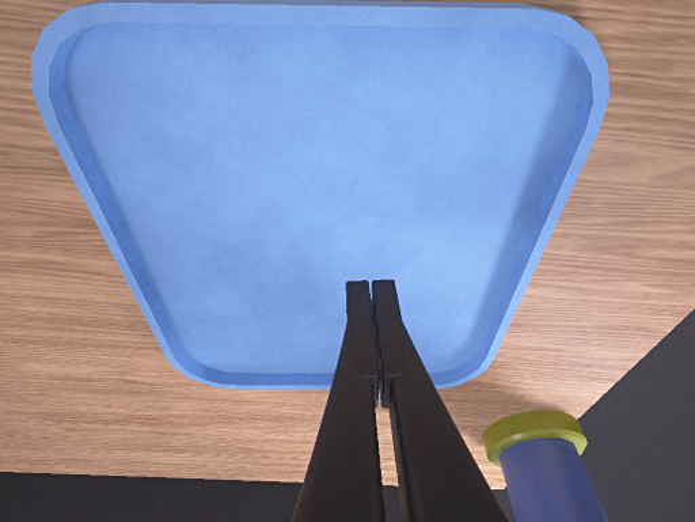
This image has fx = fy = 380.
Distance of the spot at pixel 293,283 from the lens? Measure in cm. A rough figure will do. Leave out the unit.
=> 23
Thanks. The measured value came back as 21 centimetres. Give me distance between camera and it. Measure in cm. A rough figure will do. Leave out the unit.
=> 21
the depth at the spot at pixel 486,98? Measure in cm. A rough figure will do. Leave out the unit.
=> 14
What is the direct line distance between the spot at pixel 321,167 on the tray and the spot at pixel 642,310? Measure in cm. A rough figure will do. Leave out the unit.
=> 21
